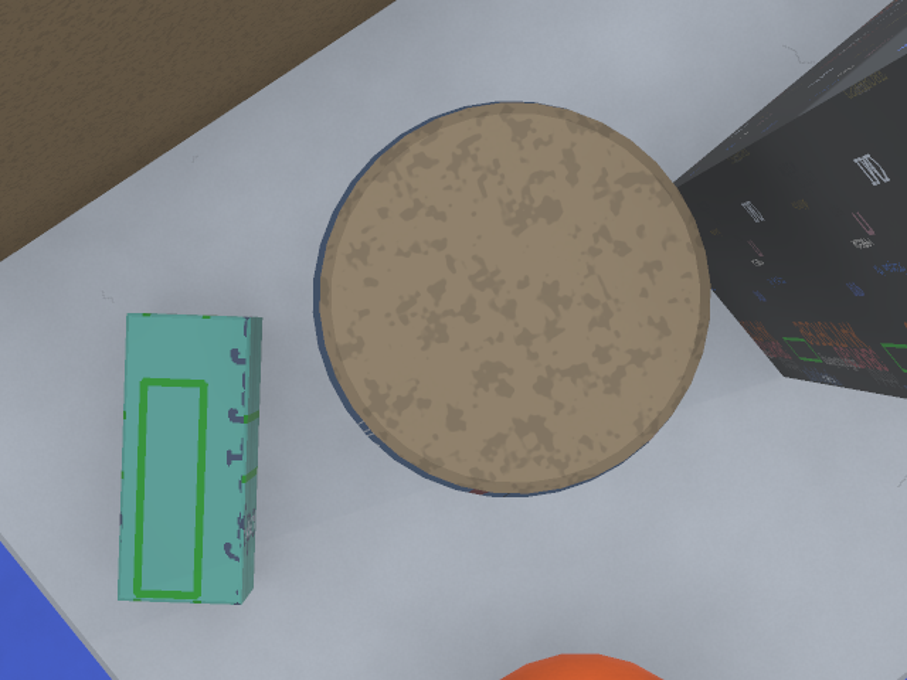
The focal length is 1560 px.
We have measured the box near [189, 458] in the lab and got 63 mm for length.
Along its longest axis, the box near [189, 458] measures 63 mm.
